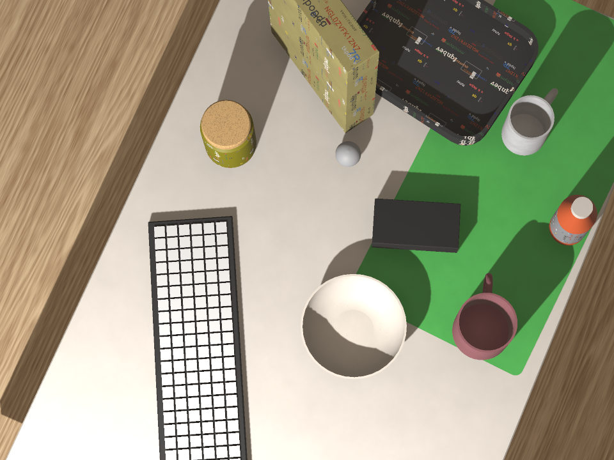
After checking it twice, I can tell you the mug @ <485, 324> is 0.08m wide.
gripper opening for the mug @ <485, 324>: 0.08m.
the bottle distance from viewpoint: 2.03m.
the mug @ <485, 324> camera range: 2.11m.
